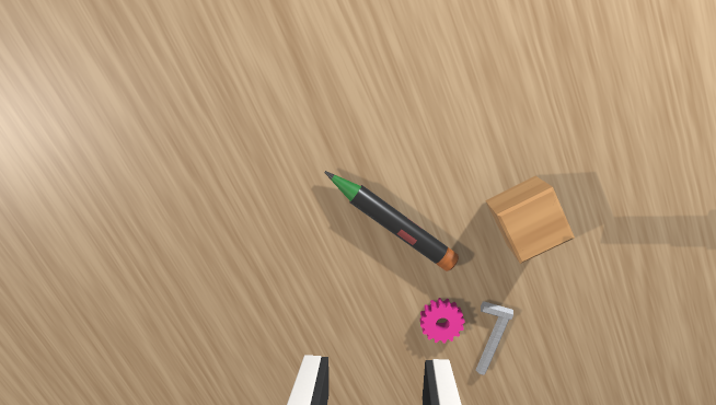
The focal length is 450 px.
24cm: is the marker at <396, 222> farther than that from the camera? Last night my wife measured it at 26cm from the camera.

Yep

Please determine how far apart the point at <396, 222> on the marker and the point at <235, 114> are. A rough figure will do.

11cm

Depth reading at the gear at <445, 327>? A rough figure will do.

The depth is 28cm.

